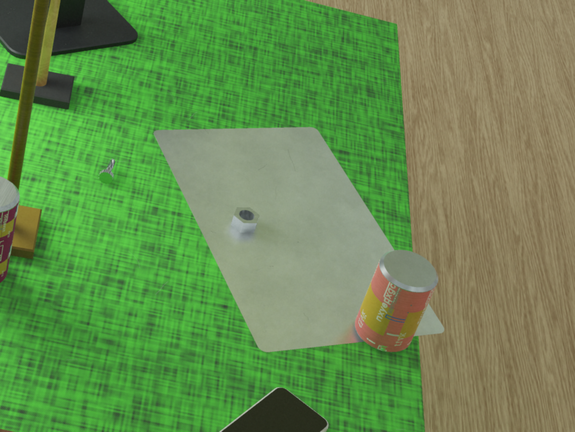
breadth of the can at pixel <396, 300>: 0.07 m
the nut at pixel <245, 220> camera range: 1.62 m
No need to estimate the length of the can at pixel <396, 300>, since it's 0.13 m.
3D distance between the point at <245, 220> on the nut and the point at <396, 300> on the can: 0.27 m
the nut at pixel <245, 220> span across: 0.03 m
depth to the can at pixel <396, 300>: 1.51 m
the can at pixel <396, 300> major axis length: 0.13 m
